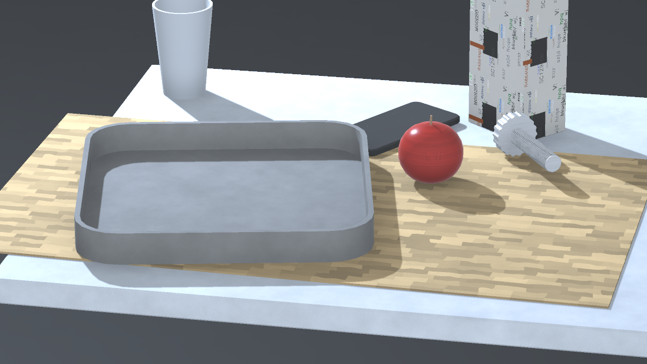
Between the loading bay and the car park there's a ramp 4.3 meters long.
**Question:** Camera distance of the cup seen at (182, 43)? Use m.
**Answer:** 3.57 meters

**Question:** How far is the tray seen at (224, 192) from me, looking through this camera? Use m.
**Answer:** 3.32 meters

